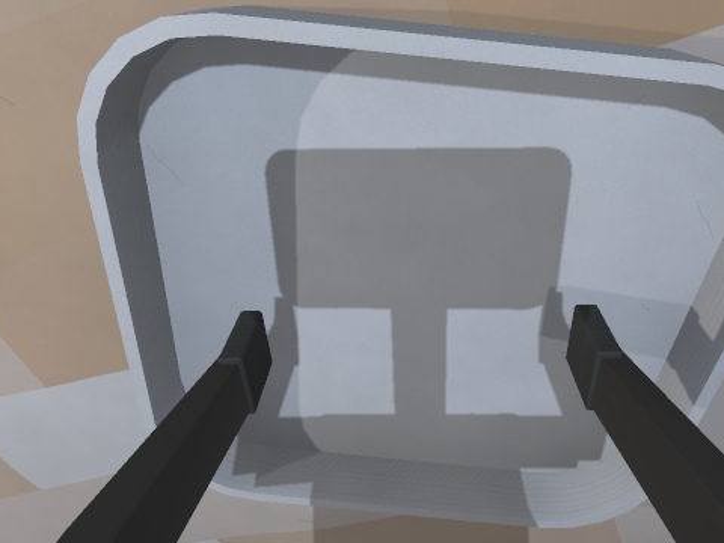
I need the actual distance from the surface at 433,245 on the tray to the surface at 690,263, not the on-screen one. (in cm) 8.2 centimeters.
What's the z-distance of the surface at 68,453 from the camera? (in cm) 24 centimeters.
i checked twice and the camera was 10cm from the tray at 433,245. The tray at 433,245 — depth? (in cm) 10 centimeters.
